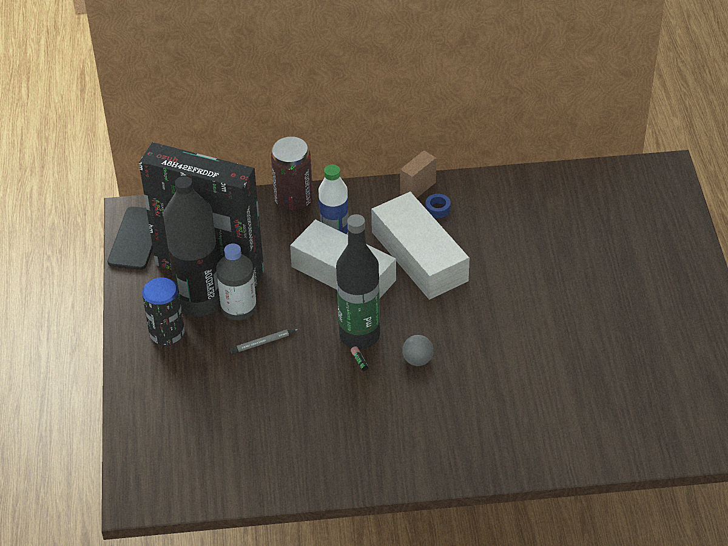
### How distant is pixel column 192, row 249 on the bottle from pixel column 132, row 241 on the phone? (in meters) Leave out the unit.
0.3

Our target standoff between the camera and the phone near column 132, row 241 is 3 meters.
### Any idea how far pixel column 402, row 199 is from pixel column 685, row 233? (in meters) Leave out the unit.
0.56

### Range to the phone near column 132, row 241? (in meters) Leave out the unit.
3.27

